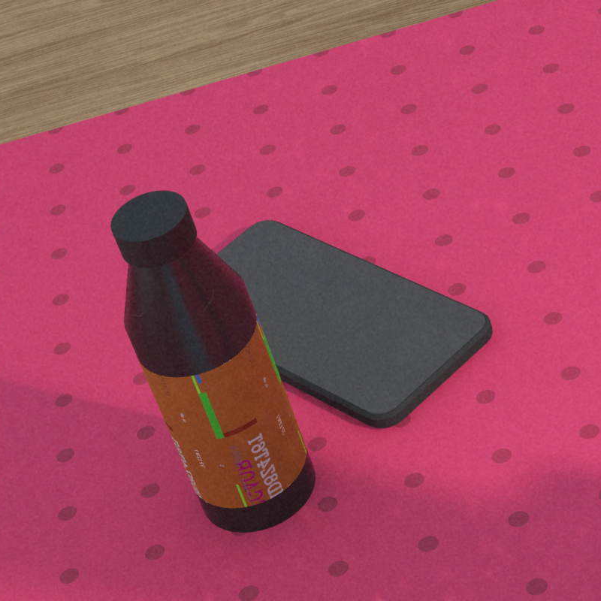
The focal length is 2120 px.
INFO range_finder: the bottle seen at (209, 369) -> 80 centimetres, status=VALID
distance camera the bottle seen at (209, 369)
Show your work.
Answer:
Distance from the camera ≈ 80.0 cm (as stated)
There's nothing to calculate: the depth is 80.0 cm.
